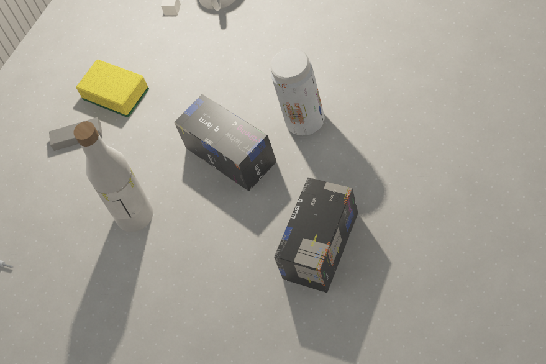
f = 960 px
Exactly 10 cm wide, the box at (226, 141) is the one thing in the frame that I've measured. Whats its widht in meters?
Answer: 0.1 m
